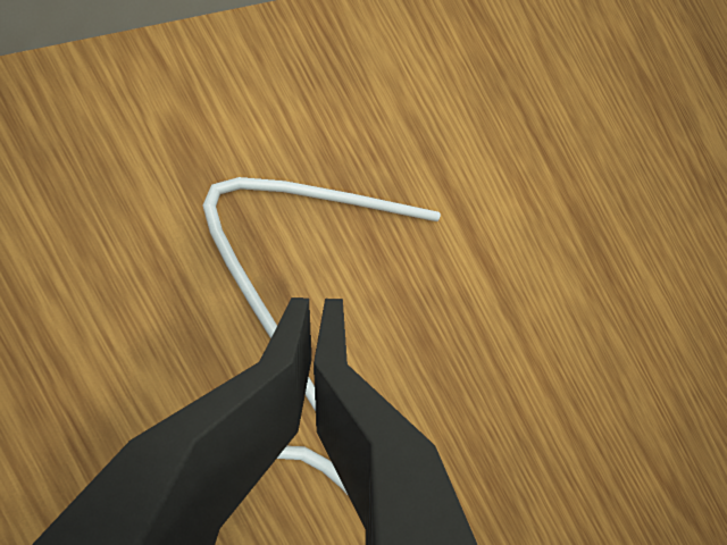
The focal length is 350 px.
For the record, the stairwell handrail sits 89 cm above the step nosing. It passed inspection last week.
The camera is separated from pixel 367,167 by 23.7 cm.
